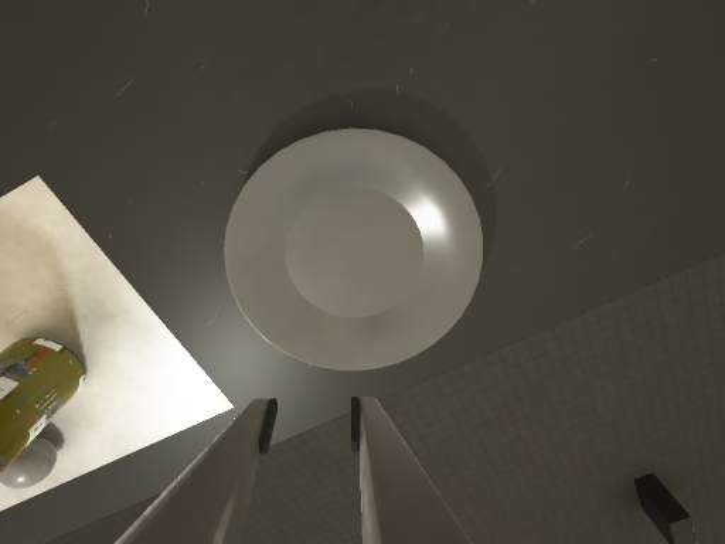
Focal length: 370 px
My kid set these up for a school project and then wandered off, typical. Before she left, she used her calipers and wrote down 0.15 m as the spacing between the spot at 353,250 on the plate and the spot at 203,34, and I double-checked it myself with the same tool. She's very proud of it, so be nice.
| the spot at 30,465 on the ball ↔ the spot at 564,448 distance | 1.537 m |
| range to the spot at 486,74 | 0.221 m |
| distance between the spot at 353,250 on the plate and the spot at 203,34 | 0.15 m |
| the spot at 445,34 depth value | 0.212 m |
